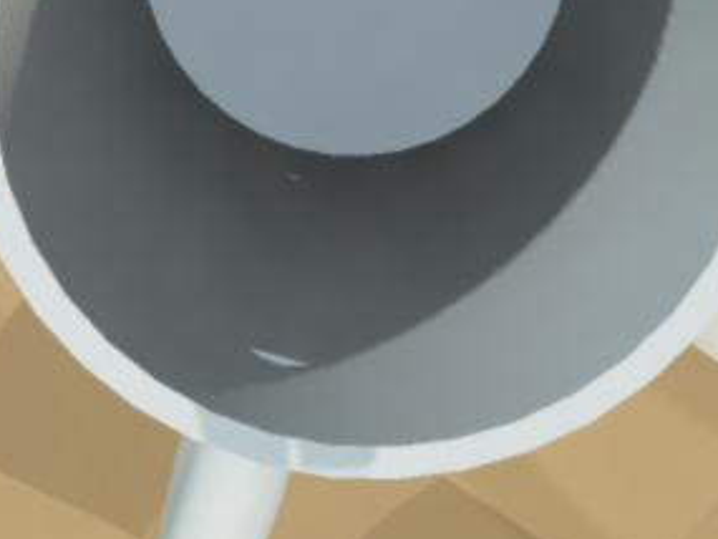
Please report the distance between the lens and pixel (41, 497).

23.5 cm

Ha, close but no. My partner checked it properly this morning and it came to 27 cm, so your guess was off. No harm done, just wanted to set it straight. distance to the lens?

27 cm

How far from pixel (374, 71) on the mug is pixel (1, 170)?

11.7 cm

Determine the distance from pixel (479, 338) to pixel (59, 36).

5.9 cm

